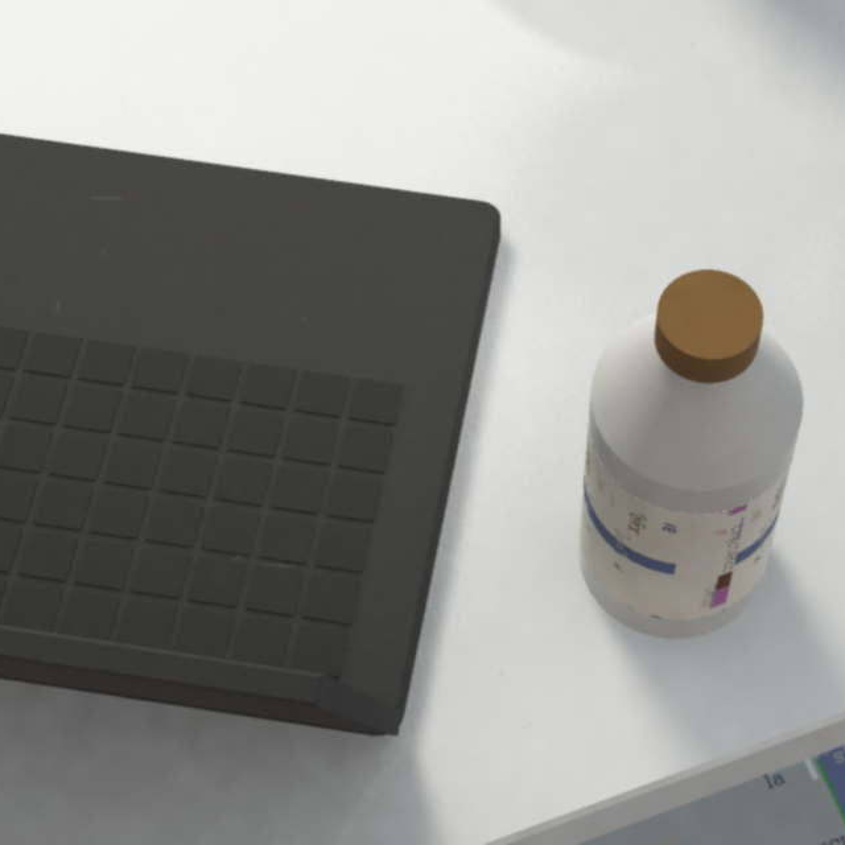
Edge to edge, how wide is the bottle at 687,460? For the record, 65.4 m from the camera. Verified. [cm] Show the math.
65.4 m can't be right, so I'll go by the picture.
Distance from the camera ≈ 65.4 cm
Edge pixels: (588, 430), (787, 477)
Size in the image = √((787 - 588)² + (477 - 430)²) = 204 px
Focal length ≈ 2190 px
Real size = distance from the camera · size in the image / focal length = 65.4 · 204 / 2190 = 6.1 cm
